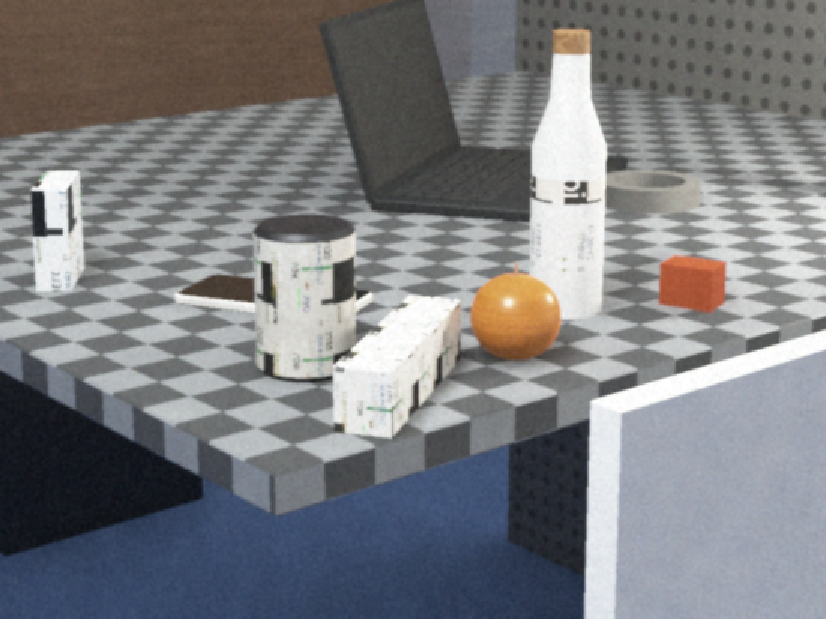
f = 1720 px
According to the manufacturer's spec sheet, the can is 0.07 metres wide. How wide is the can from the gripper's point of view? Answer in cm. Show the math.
Real size: about 7.0 cm, as given
There's nothing to calculate: the width is 7.0 cm.
